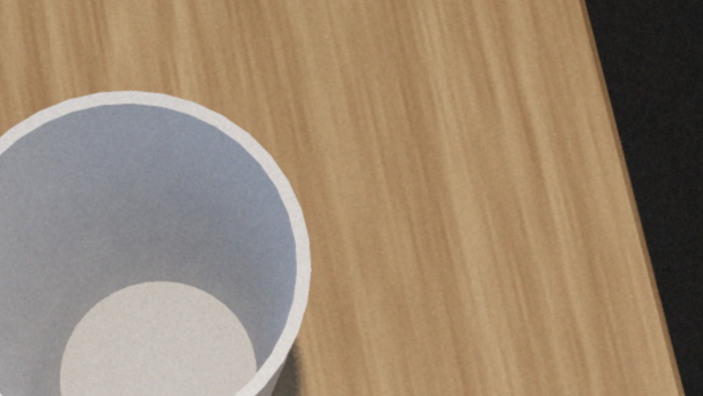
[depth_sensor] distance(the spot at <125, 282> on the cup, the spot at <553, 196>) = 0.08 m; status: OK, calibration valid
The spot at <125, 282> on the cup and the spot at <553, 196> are 0.08 m apart.
